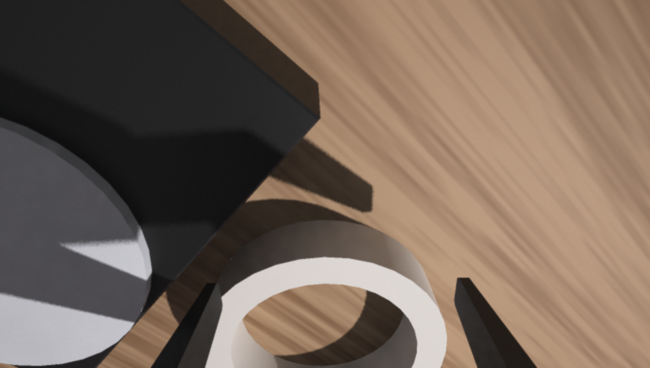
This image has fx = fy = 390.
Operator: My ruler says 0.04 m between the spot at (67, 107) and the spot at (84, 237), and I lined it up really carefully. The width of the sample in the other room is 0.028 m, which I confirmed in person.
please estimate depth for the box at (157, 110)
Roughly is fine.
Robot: 0.11 m.
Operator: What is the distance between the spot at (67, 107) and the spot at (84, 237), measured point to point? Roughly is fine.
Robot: 0.04 m.
